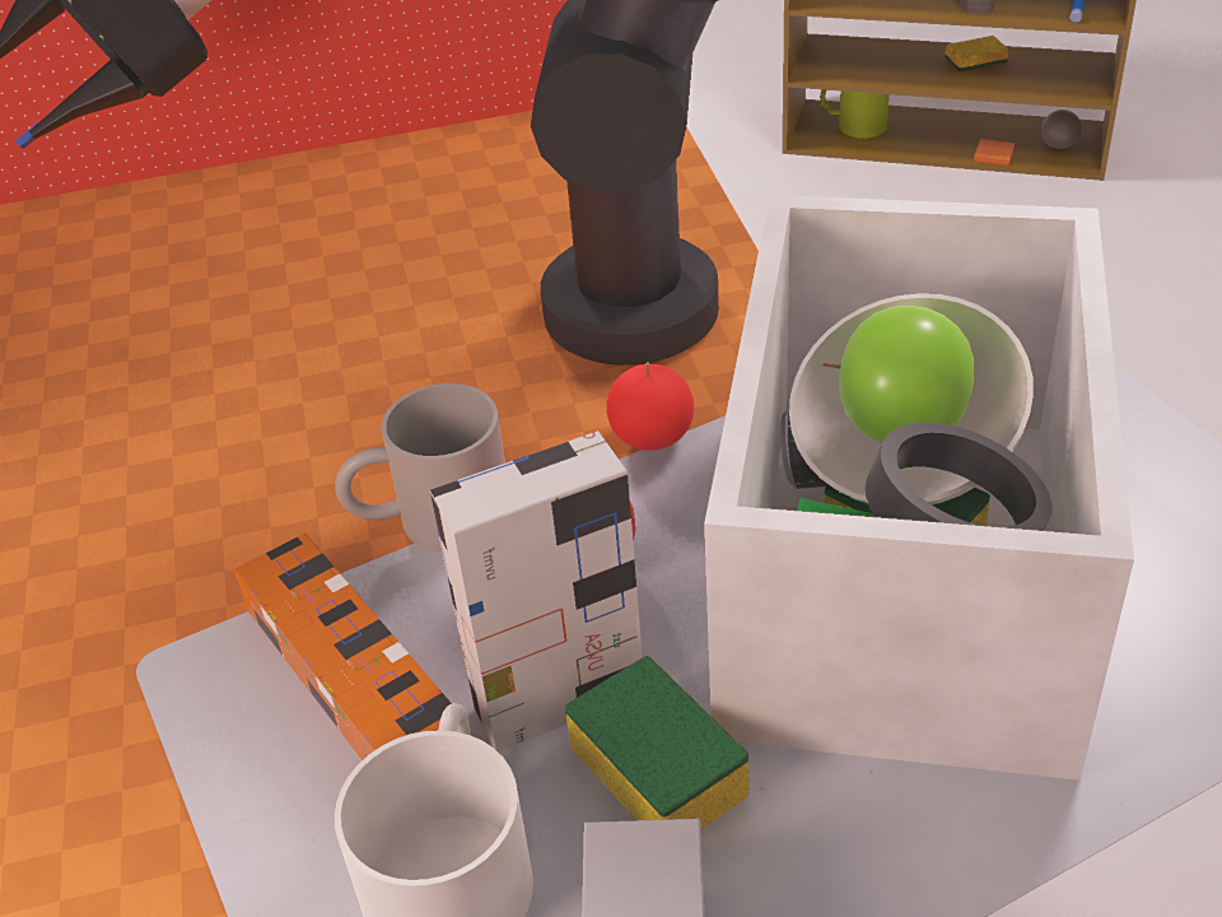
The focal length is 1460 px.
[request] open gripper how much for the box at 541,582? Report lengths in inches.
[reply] The true width of the box at 541,582 is 3.8 inches.
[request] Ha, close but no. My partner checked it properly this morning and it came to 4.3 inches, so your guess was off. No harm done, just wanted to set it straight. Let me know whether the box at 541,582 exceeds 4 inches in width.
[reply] Yes
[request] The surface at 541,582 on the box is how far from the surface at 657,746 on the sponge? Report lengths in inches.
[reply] The vector from the surface at 657,746 on the sponge to the surface at 541,582 on the box has a length of 4.8 inches.
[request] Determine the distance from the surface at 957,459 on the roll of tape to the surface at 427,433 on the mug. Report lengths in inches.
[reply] The direct distance between the surface at 957,459 on the roll of tape and the surface at 427,433 on the mug works out to 15.6 inches.
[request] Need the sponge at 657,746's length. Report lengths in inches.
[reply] The true length of the sponge at 657,746, not its pixel size, is 4.3 inches.
